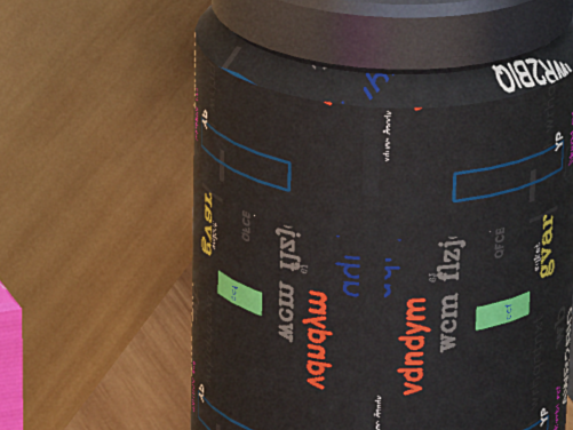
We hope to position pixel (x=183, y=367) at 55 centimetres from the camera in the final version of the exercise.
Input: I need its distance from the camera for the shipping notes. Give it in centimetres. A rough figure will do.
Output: about 91 centimetres
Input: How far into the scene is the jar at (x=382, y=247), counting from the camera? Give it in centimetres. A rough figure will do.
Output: about 74 centimetres
